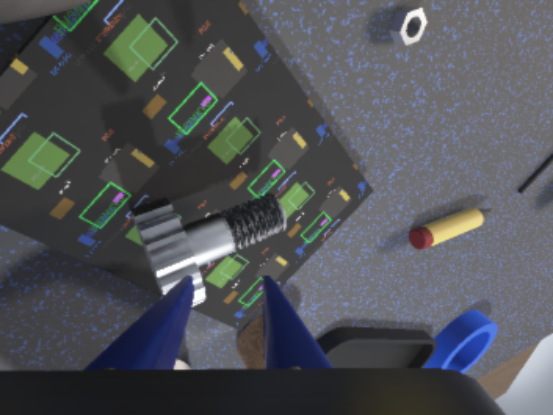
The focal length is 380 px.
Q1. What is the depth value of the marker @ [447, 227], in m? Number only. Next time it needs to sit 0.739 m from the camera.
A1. 0.315

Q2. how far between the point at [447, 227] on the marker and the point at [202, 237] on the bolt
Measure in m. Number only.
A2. 0.232

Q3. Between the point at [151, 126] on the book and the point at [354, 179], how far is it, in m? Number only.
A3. 0.129

